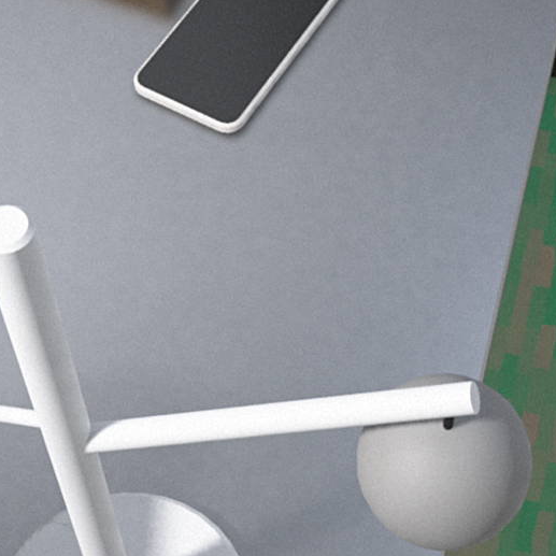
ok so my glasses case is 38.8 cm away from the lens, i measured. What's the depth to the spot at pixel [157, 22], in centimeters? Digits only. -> 99.6
